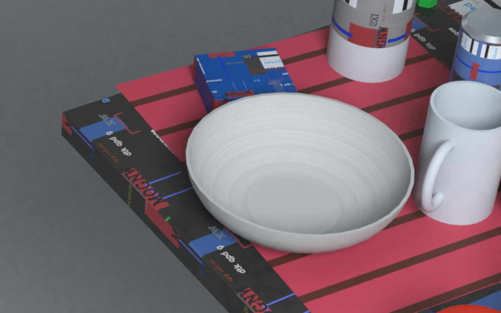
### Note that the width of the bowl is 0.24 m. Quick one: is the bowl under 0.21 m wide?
no

